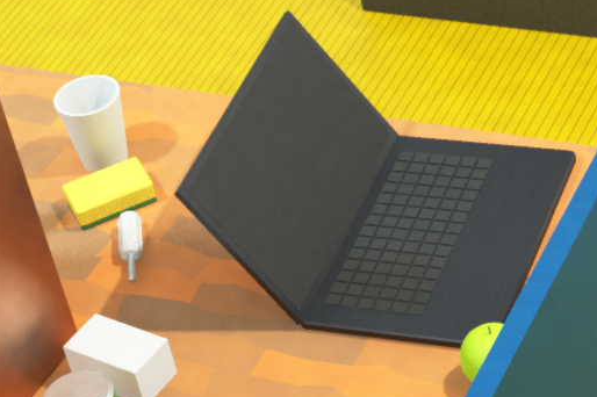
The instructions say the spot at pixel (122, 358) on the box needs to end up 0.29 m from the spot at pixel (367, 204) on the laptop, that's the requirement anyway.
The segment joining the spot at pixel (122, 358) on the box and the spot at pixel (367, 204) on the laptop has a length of 0.36 m.
